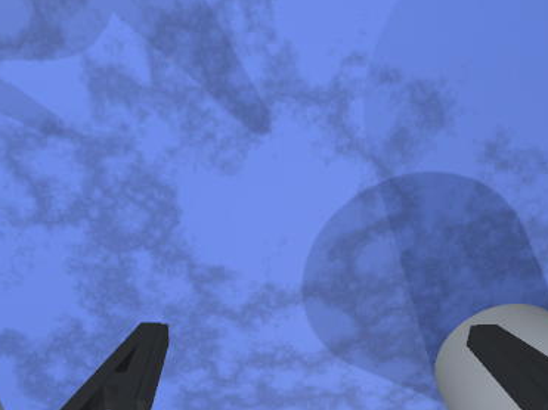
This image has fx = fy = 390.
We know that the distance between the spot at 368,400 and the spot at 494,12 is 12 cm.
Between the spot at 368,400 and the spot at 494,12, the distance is 12 cm.
